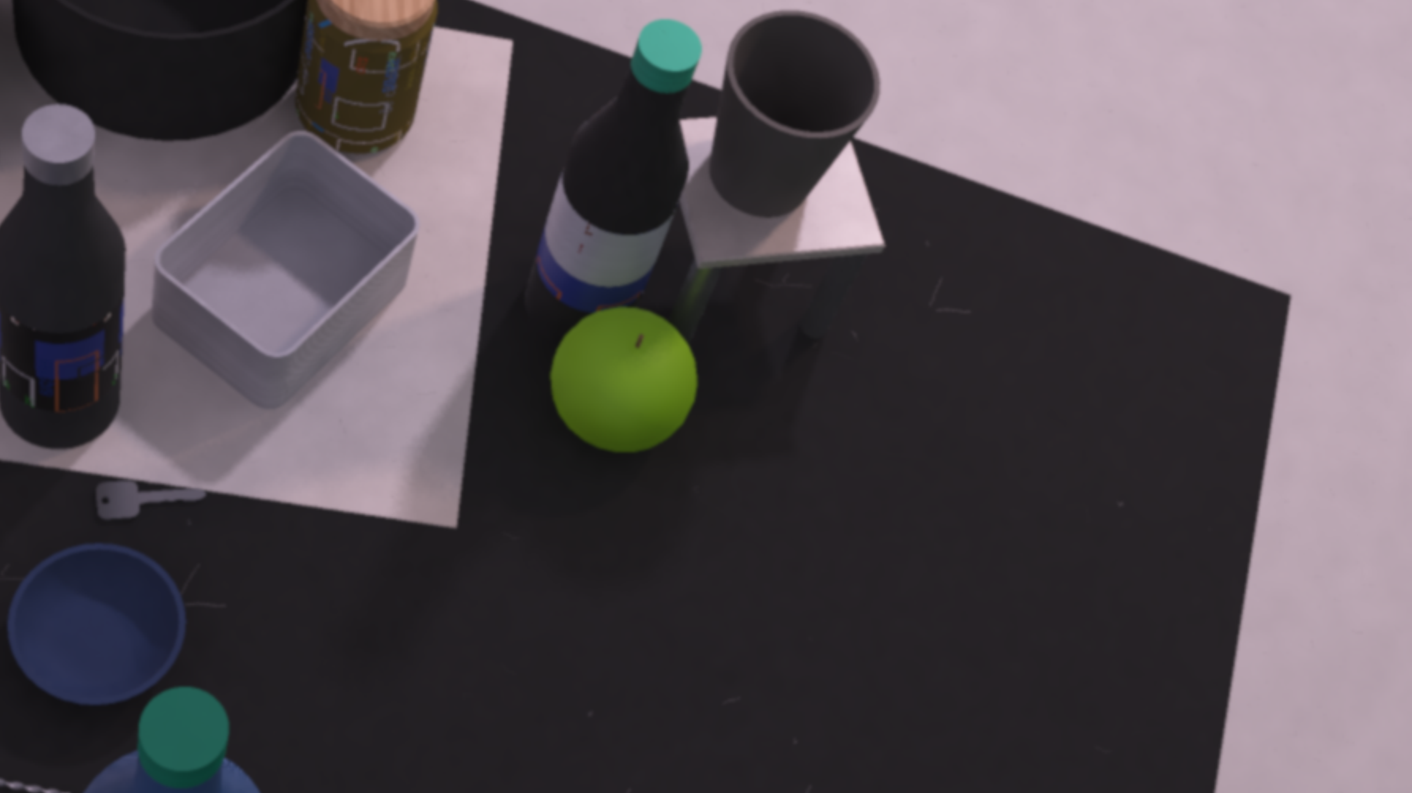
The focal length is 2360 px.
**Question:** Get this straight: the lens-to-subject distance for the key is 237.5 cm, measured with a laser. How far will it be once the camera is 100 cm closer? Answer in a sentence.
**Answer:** That would be 137.5 cm.

